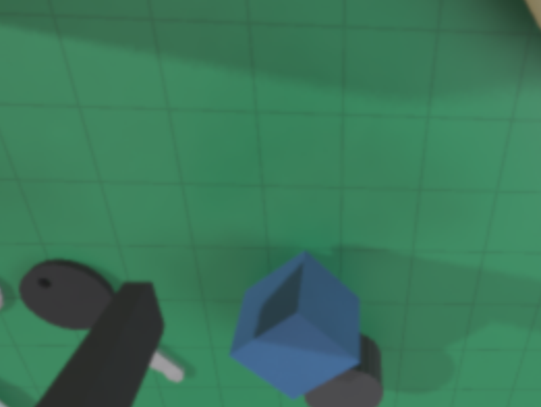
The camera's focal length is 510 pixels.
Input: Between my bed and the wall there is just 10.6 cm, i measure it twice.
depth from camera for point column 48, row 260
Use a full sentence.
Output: The camera is separated from point column 48, row 260 by 16.4 cm.
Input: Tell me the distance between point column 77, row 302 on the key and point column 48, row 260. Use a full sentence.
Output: Measured in 3D, the distance from point column 77, row 302 on the key to point column 48, row 260 is 1.5 cm.
